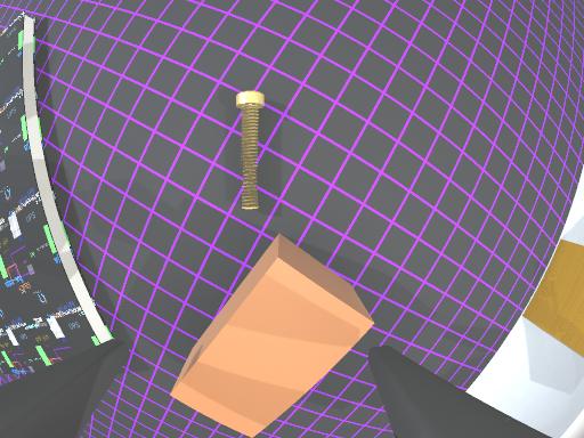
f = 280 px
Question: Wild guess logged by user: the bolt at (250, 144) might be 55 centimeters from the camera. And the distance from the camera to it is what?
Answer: About 11.8 centimeters.

